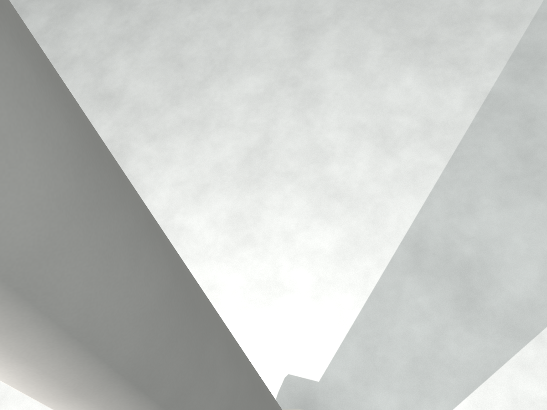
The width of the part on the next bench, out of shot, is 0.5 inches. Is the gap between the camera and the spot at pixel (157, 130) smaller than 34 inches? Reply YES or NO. YES
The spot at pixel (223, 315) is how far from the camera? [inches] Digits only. 23.7
